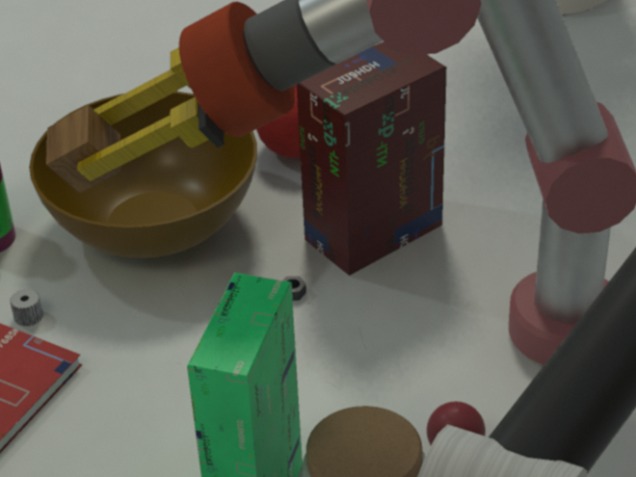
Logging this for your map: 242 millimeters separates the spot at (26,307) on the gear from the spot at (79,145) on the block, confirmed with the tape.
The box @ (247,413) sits 917 millimeters from the camera.
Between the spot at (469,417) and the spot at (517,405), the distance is 445 millimeters.
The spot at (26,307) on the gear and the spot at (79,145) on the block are 242 millimeters apart.
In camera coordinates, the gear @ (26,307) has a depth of 1185 millimeters.
